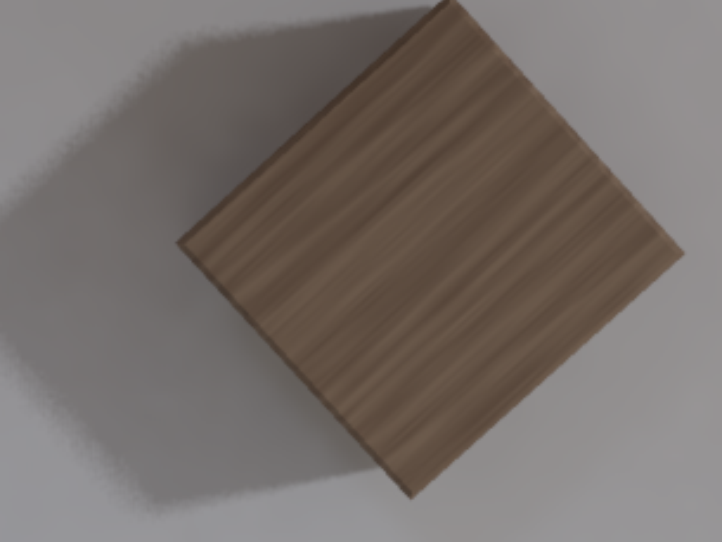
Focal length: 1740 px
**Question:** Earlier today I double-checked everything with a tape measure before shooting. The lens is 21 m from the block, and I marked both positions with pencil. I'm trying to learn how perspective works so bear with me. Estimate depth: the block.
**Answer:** That 21 m doesn't fit this picture. I'd estimate 20.9 cm.

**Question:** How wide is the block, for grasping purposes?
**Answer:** Around 4.4 cm.

